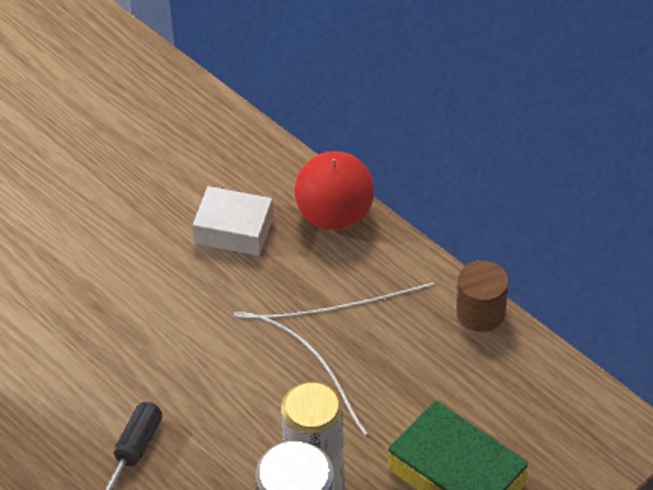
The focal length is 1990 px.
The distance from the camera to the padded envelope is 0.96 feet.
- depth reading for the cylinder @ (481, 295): 6.2 feet
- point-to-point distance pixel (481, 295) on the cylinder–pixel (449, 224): 4.5 feet
